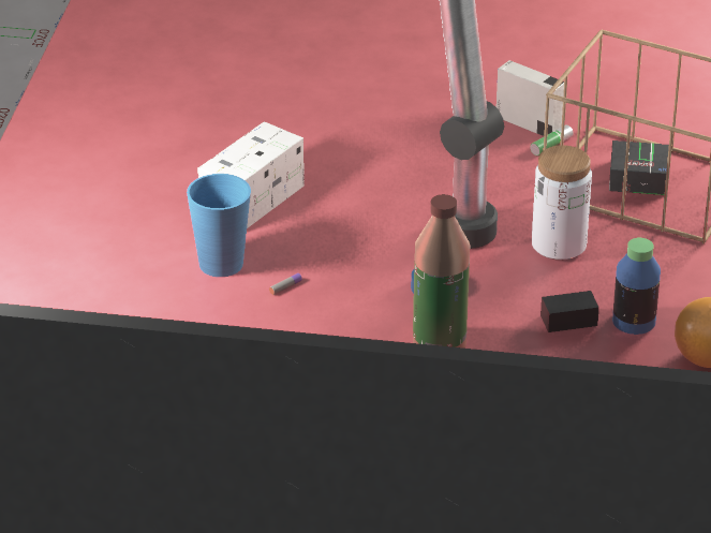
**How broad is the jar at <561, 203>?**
Roughly 7 centimetres.

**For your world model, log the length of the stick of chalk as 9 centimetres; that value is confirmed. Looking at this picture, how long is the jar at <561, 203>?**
Roughly 14 centimetres.

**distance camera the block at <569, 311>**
Roughly 285 centimetres.

